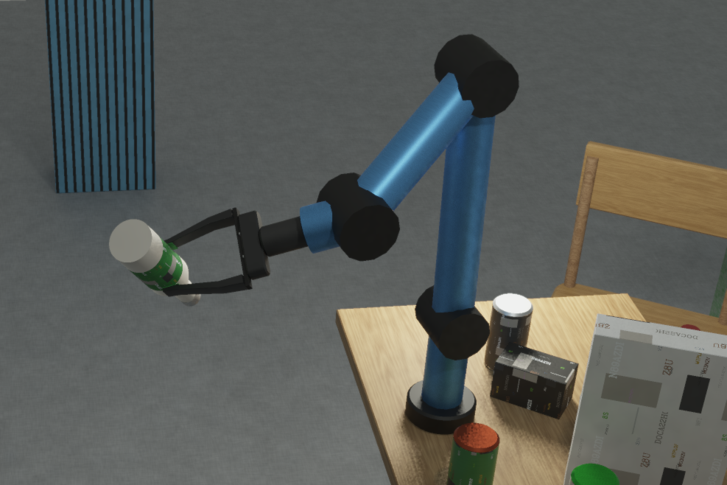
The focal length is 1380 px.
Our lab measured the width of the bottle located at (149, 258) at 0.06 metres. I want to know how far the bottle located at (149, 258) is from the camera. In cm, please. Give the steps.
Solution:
True size = 6.0 cm (your figure)
Edge pixels: (134, 274), (165, 243)
Size in the image = sqrt((165 - 134)^2 + (274 - 243)^2) = 44 px
Distance from the camera = focal length * true size / size in the image = 1380 * 6.0 / 44 = 188.2 cm
